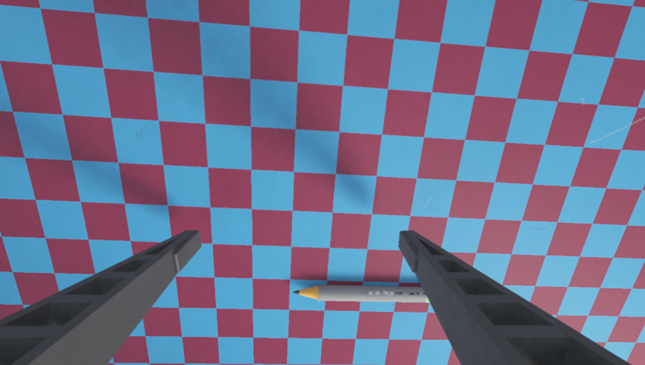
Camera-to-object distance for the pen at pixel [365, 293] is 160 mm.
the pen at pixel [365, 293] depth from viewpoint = 160 mm.
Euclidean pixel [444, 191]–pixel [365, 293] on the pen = 78 mm.
